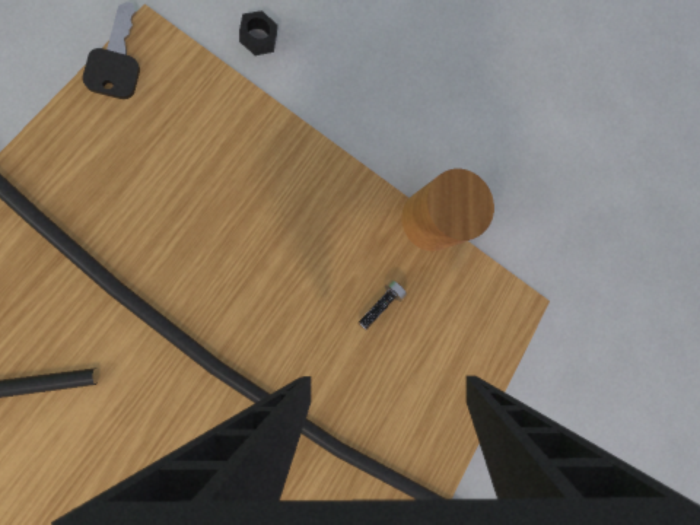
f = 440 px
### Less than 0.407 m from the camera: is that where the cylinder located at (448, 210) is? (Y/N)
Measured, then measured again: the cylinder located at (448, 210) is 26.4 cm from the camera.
Y

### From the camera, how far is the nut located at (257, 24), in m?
Approximately 0.301 m

